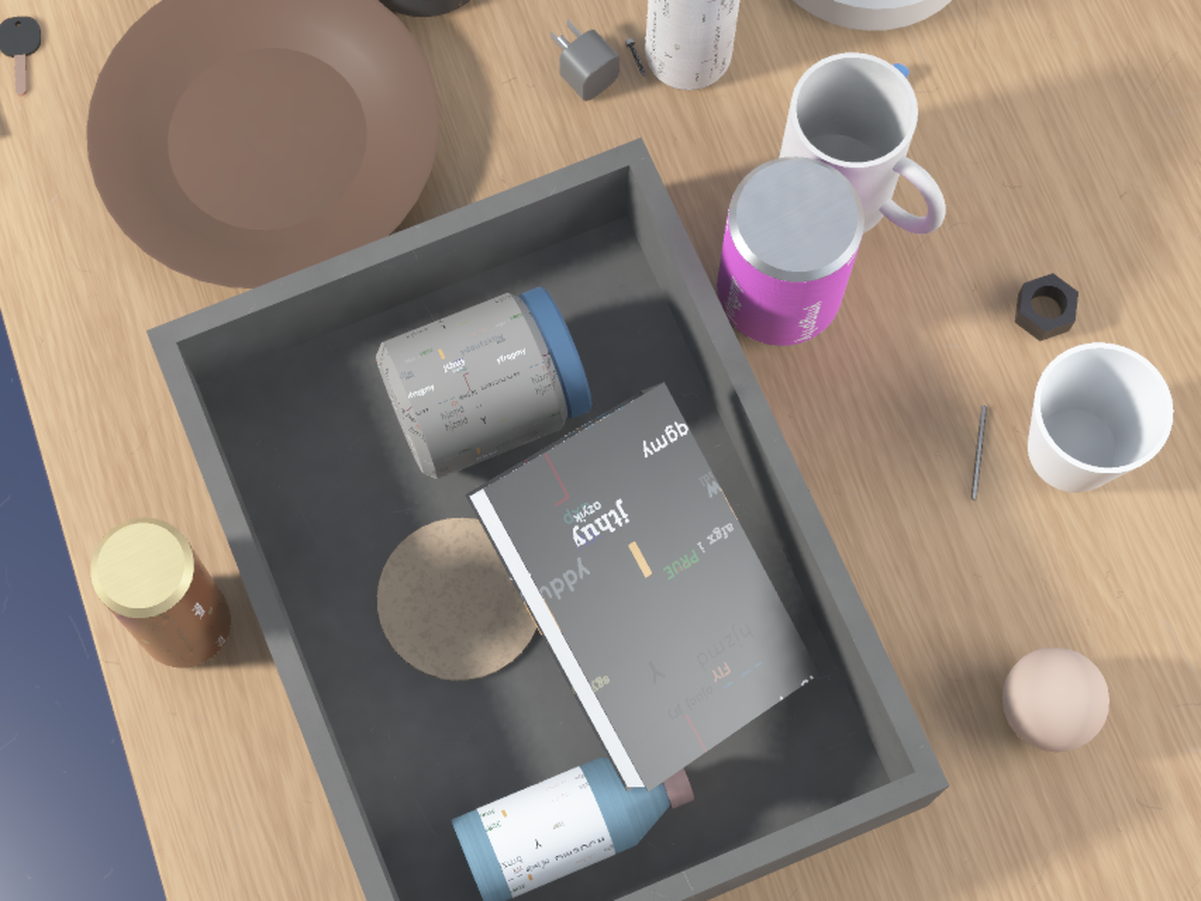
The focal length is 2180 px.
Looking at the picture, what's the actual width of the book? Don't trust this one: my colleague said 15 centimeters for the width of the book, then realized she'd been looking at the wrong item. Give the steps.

Depth ~ 115.9 cm
Endpoints: (546, 644), (745, 536)
Size in pixels = sqrt((745 - 546)**2 + (644 - 536)**2) = 226 px
True size = depth * size in pixels / focal length = 115.9 * 226 / 2180 = 12.0 cm
